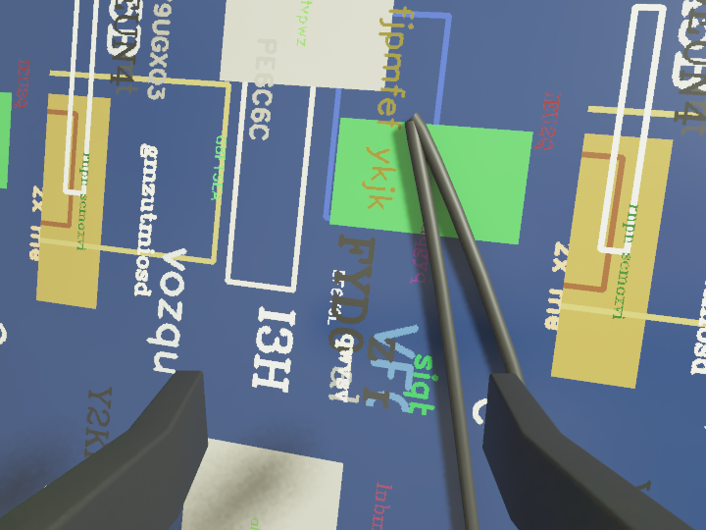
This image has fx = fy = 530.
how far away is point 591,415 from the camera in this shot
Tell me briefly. 191mm.
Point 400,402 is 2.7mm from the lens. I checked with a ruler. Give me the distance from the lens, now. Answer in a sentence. I think there's been a mix-up: it looks like 203mm, not 2.7mm.
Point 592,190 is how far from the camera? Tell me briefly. Roughly 186mm from the viewpoint.
